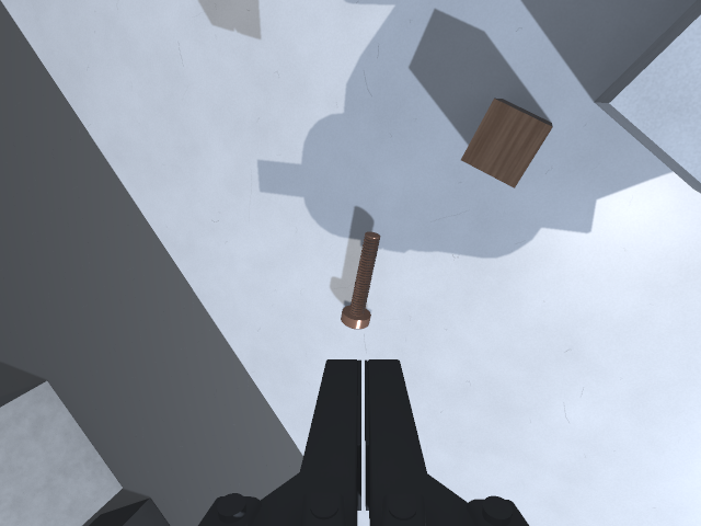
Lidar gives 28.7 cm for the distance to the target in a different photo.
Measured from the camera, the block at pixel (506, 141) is 15.9 cm away.
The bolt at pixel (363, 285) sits 22.5 cm from the camera.
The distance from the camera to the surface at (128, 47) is 24.5 cm.
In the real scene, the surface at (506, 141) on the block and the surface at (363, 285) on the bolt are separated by 9.8 cm, point to point.
